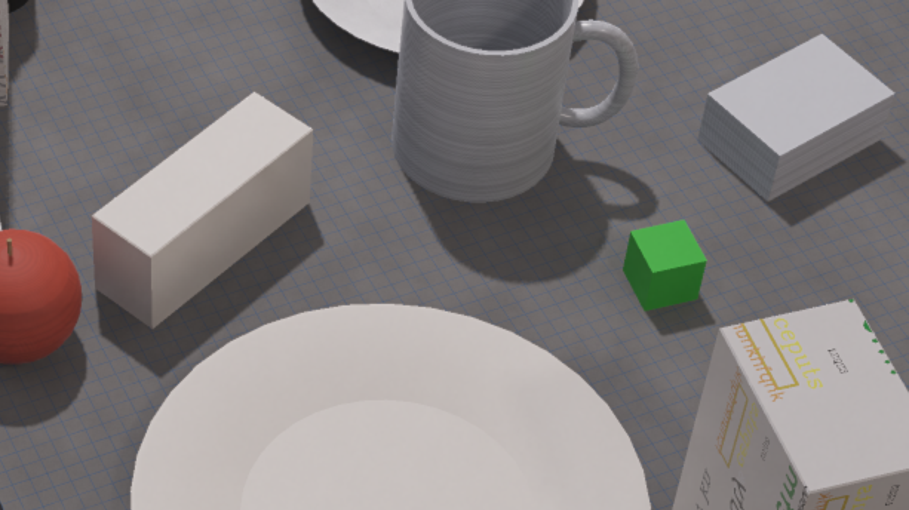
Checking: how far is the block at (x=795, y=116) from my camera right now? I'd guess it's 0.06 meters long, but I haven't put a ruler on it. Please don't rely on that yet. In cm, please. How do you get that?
Physical span ≈ 9.3 cm
Opposite edges: (719, 158), (871, 74)
Apparent span = √((871 - 719)² + (158 - 74)²) = 174 px
Focal length ≈ 2460 px
Distance from the camera = focal length × physical span / apparent span = 2460 × 9.3 / 174 = 131.5 cm
